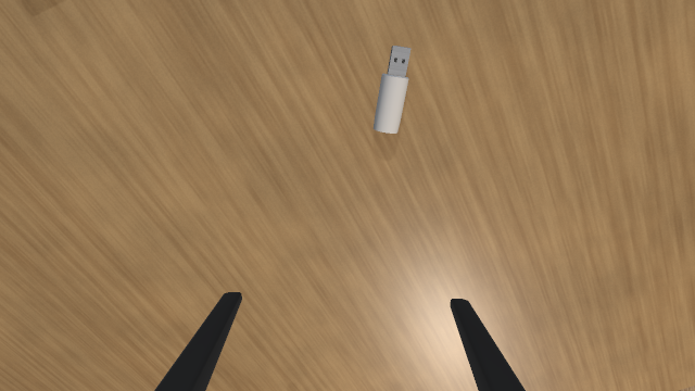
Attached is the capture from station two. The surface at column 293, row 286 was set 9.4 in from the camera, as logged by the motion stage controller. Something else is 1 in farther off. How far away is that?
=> 10.4 in.
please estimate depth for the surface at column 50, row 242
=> 8.8 in.
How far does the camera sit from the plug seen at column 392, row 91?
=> 6.8 in.
